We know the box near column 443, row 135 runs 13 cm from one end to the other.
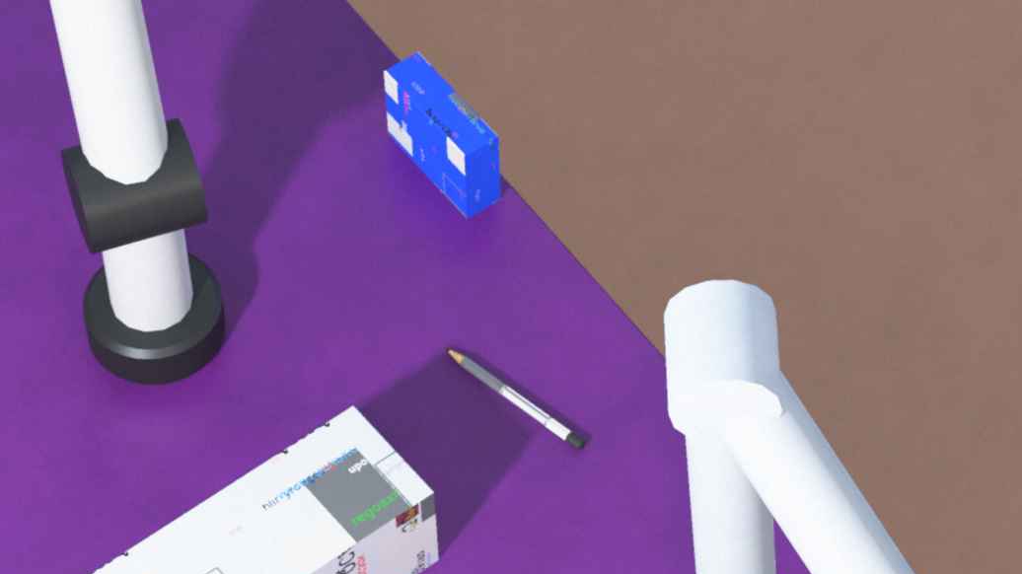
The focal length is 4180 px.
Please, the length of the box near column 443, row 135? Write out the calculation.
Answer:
Actual size ~ 13.0 cm (from the question)
Answer: 13.0 cm
